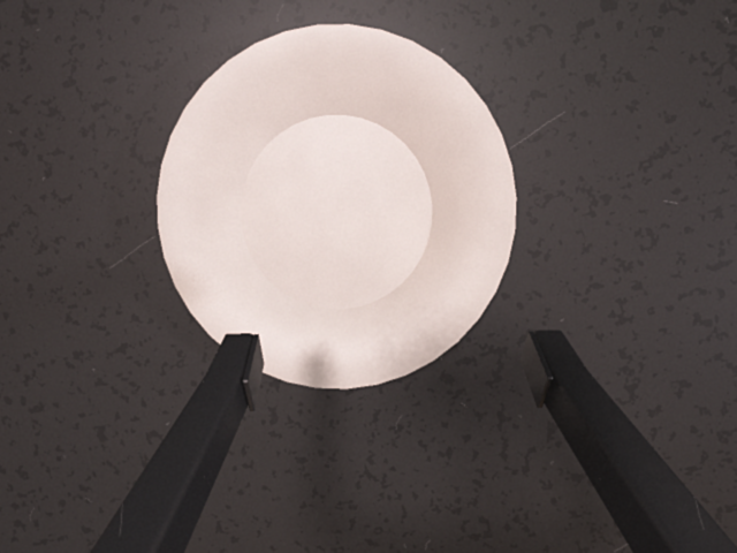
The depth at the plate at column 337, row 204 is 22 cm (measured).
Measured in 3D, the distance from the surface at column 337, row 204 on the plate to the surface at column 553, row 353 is 12 cm.
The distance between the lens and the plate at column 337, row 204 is 22 cm.
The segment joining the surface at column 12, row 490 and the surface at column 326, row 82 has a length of 26 cm.
